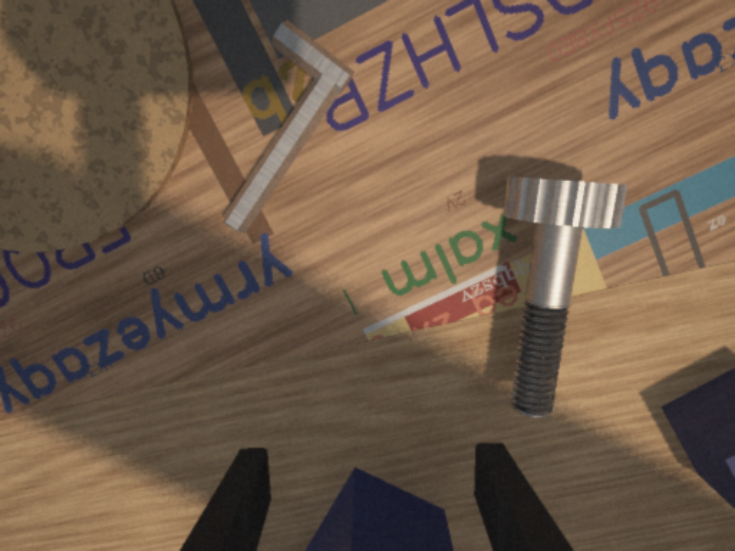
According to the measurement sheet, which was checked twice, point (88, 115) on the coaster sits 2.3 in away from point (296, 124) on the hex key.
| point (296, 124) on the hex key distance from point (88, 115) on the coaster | 2.3 in |
